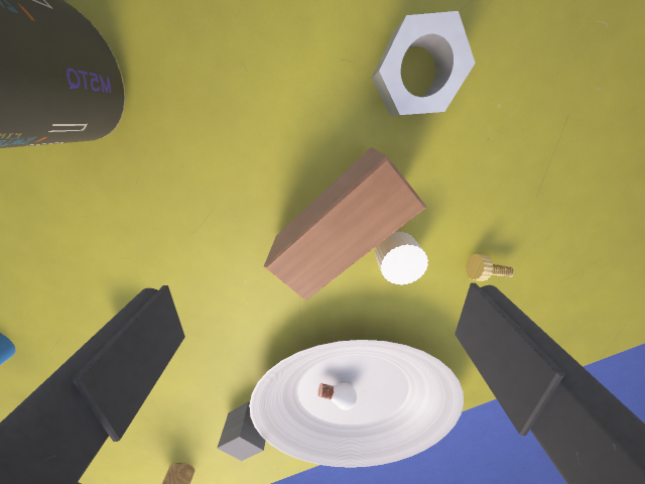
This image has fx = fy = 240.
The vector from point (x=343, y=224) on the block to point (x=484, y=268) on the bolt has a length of 0.11 m.
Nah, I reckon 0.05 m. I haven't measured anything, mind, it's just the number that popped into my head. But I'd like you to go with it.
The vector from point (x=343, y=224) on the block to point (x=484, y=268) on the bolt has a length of 0.11 m.
